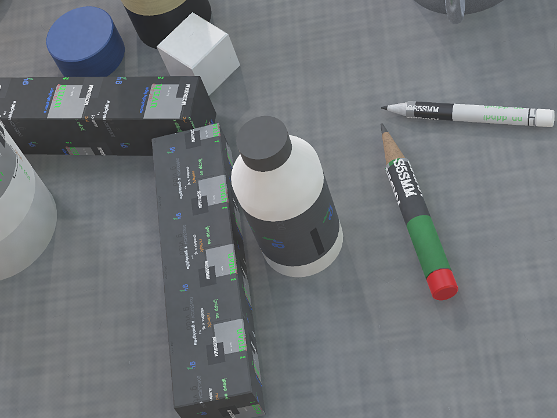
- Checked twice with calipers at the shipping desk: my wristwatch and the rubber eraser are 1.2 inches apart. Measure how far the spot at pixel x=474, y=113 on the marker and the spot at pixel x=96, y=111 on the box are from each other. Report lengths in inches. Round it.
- 10 inches
